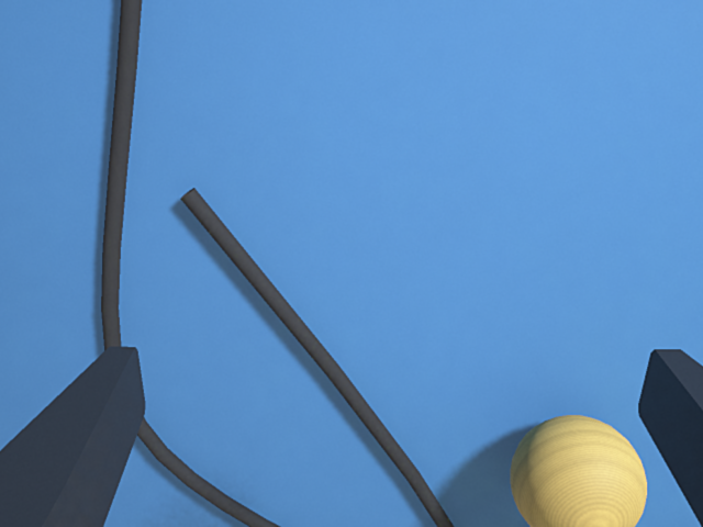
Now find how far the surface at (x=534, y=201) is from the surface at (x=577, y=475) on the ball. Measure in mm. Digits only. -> 85
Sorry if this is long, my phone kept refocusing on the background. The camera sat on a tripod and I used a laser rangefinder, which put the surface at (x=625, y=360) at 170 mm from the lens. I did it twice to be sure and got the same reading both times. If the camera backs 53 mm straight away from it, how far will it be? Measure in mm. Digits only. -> 223
